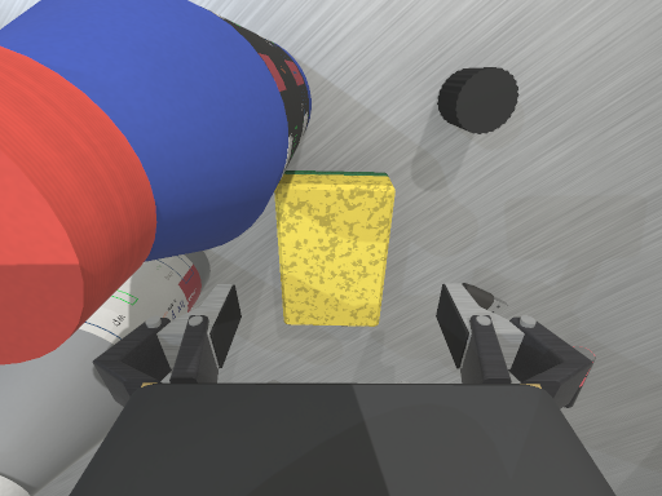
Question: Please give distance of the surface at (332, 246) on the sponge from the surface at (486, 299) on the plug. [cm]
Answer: 10.6 centimeters

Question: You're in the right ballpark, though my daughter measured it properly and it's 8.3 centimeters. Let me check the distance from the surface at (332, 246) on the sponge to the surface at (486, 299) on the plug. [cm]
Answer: 8.3 centimeters

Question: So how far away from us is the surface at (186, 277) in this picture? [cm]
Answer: 12.9 centimeters

